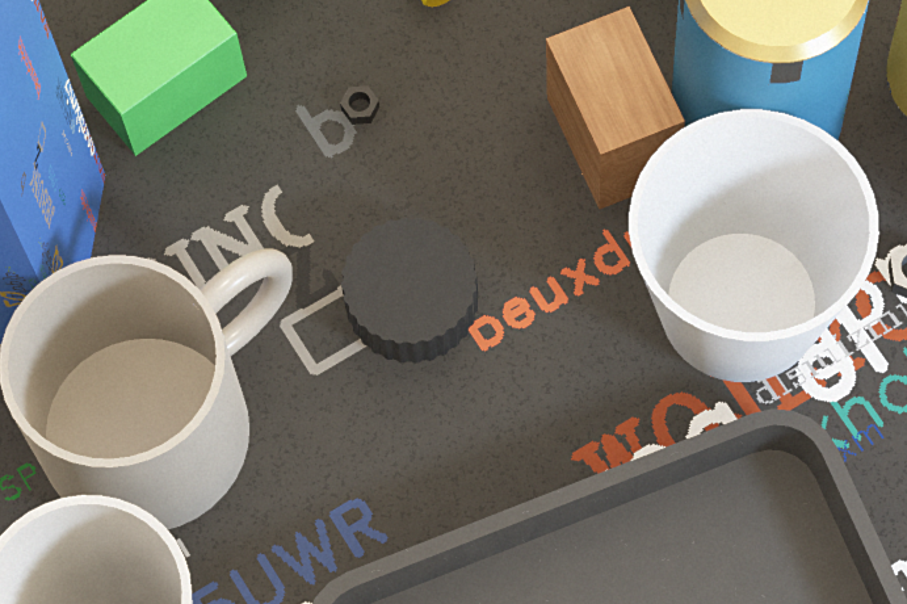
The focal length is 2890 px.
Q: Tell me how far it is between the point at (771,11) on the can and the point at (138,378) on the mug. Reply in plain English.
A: Straight-line distance, the point at (771,11) on the can to the point at (138,378) on the mug: 274 millimetres.
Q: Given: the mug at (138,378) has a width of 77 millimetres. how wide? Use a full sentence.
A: Edge to edge, the mug at (138,378) spans 77 millimetres.
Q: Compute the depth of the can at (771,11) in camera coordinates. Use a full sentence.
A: Seen from the camera, the can at (771,11) lies at a depth of 906 millimetres.
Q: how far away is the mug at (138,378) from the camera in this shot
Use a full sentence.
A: The z-distance from the camera to the mug at (138,378) is 978 millimetres.
